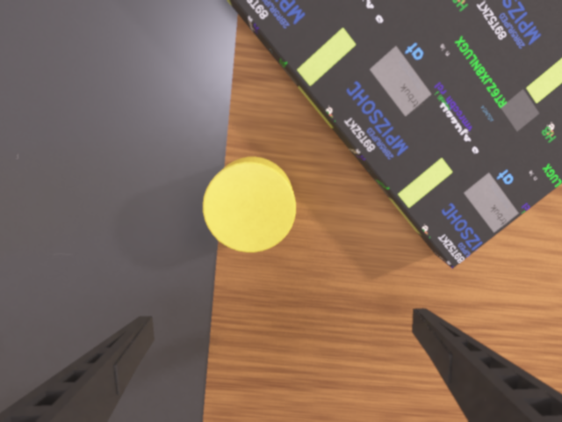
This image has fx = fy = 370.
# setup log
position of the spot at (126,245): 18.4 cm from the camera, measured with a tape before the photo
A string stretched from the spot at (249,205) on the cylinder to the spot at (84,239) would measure 8.8 cm.
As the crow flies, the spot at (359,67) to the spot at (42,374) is 21.8 cm.
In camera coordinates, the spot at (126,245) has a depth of 18.4 cm.
